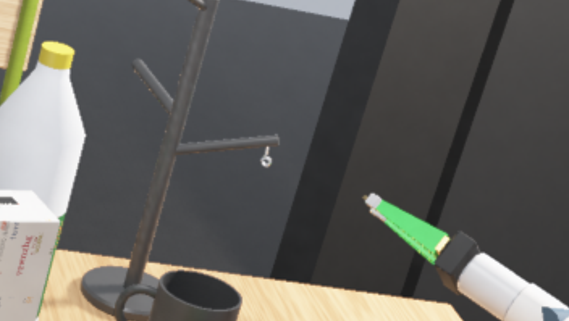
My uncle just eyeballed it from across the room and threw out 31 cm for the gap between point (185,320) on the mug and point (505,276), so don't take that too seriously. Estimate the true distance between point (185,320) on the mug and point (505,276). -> Roughly 37 cm
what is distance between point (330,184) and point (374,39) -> Roughly 33 cm
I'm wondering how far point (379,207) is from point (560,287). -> Roughly 210 cm
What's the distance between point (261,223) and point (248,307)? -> Roughly 239 cm
